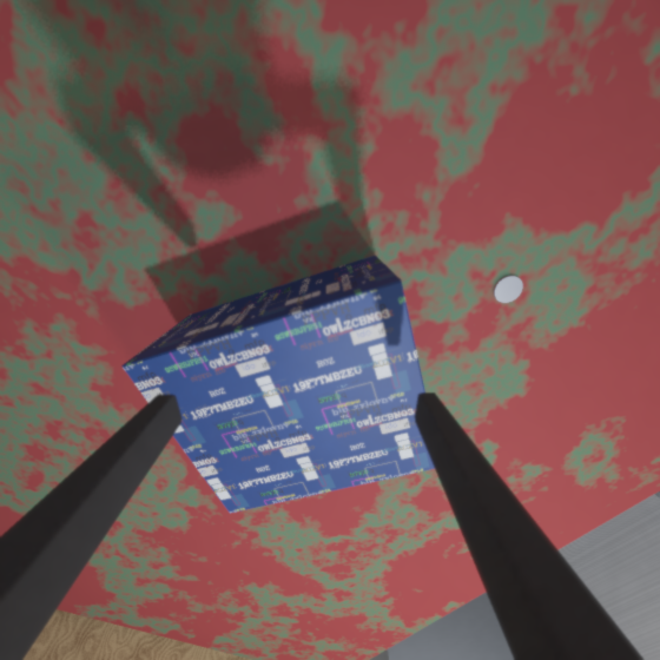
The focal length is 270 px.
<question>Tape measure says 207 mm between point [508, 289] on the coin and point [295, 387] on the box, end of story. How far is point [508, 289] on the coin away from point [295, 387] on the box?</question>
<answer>207 mm.</answer>
